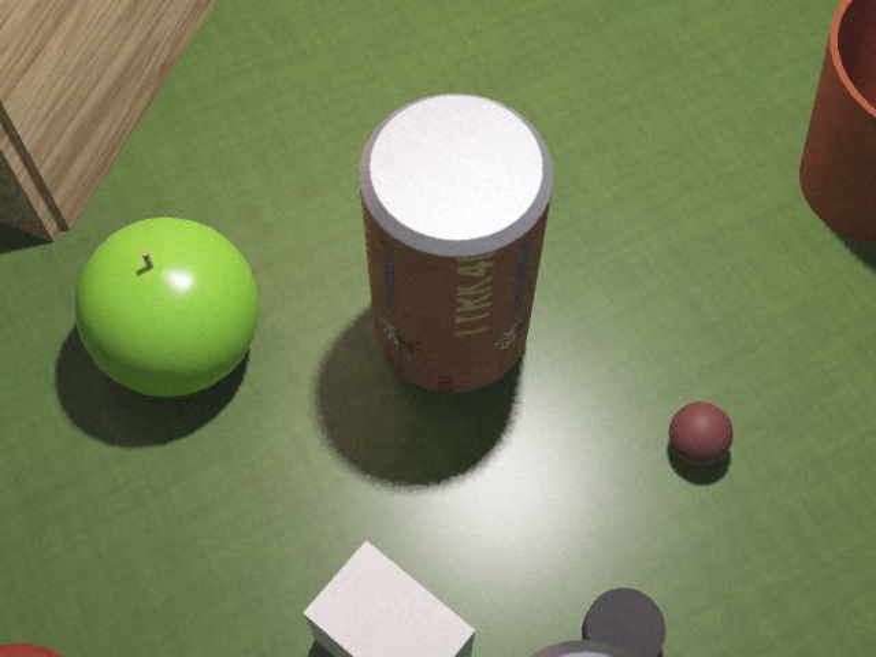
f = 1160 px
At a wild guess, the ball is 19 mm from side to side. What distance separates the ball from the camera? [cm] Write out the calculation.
Real size ≈ 2.4 cm
Edge pixels: (670, 433), (732, 433)
Size in pixels = 732 - 670 = 62 px
Depth = focal length × real size / size in pixels = 1160 × 2.4 / 62 = 44.9 cm
